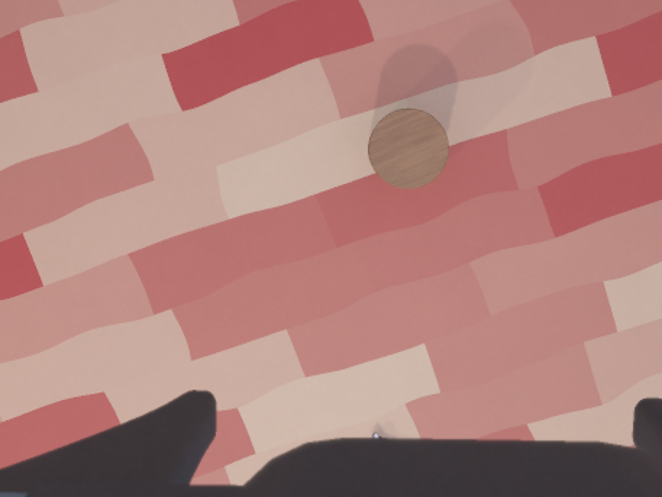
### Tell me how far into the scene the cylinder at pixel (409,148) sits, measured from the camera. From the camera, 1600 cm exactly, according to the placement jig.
1600 cm can't be right. It looks like about 32.5 cm.

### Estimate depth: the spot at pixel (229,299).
35.9 cm

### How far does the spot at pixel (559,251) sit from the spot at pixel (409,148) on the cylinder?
8.7 cm

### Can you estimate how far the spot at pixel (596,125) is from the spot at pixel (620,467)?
29.1 cm

